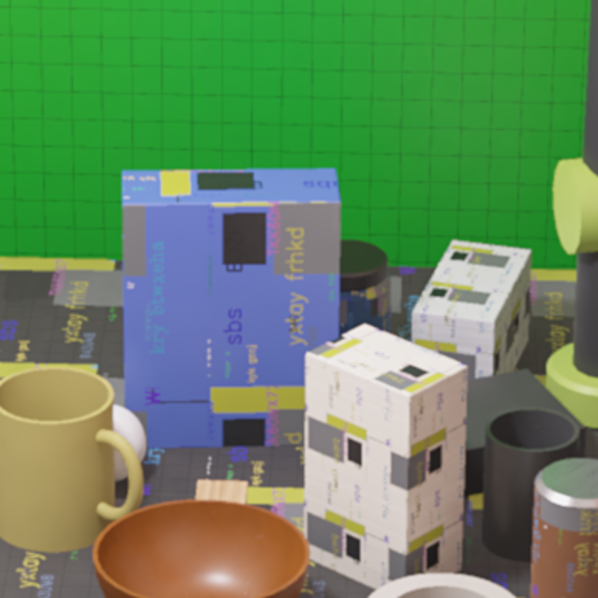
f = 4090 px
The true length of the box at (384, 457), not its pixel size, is 18 cm.
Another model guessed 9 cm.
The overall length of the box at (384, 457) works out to 18 cm.
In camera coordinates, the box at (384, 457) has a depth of 281 cm.
